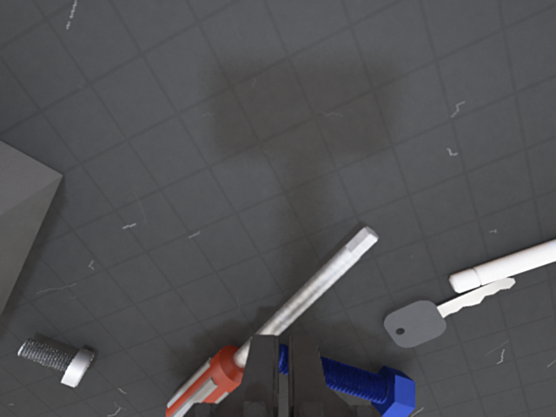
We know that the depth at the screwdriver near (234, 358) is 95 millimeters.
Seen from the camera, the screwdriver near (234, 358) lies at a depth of 95 millimeters.
